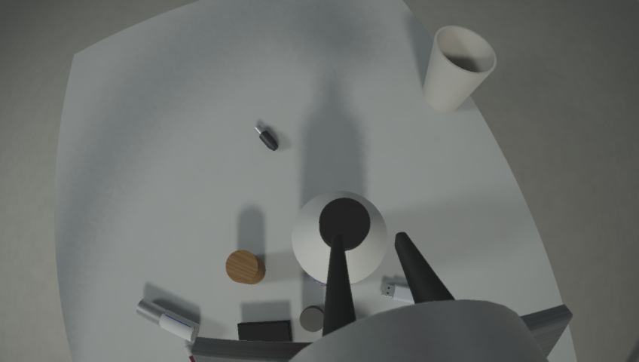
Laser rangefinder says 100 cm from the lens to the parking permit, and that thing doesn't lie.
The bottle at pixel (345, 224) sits 17.7 cm from the camera.
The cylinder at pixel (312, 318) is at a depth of 26 cm.
